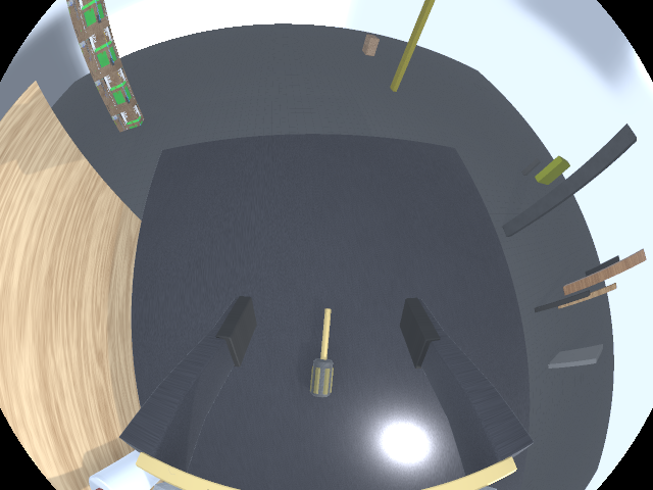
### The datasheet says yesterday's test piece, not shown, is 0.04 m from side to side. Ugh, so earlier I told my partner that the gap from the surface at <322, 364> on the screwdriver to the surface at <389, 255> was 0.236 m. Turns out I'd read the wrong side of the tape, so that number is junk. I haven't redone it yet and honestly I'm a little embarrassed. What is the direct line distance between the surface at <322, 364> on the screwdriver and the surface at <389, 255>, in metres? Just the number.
0.188

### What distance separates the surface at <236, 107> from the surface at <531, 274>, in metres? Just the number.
2.499

